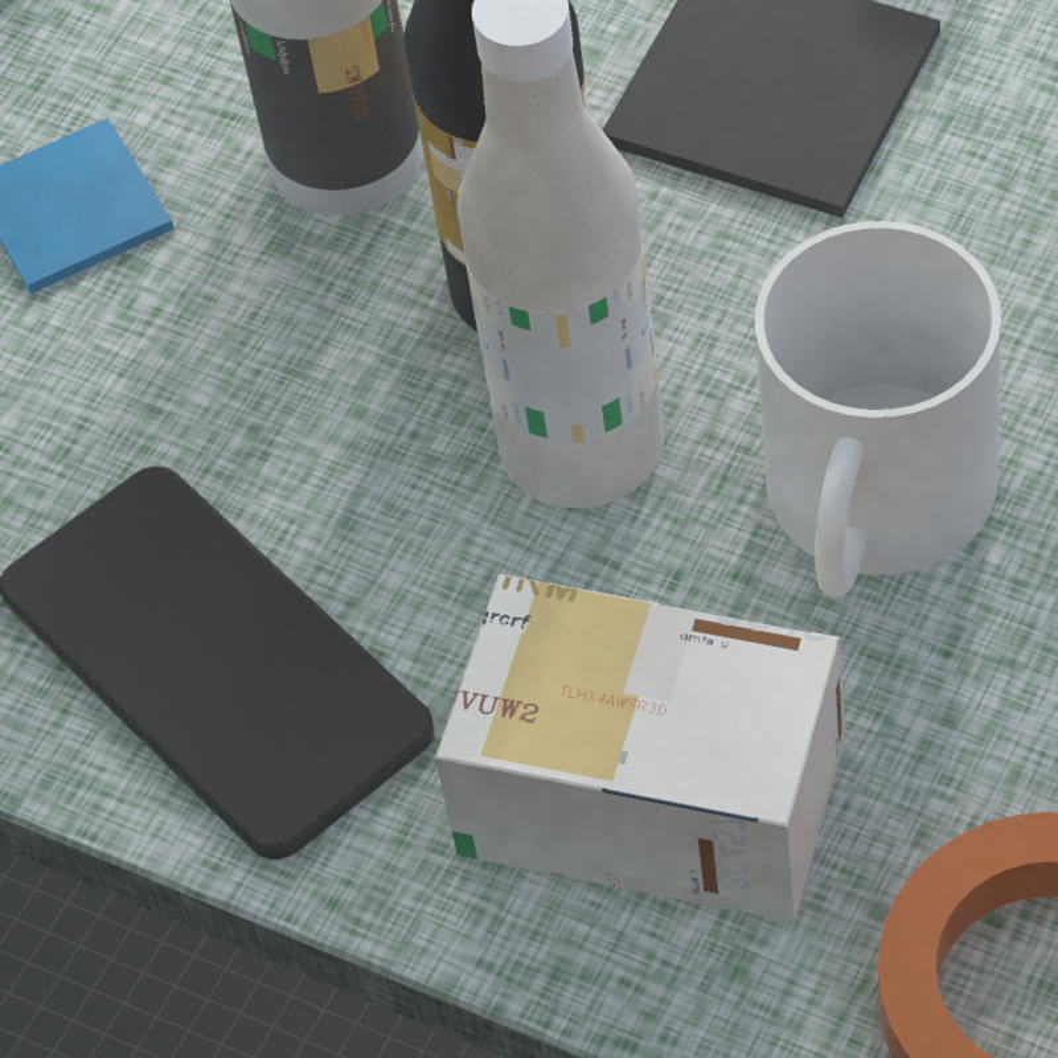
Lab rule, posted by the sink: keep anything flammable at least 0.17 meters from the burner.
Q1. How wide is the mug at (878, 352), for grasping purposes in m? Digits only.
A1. 0.08

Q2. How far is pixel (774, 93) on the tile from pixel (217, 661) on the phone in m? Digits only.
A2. 0.32

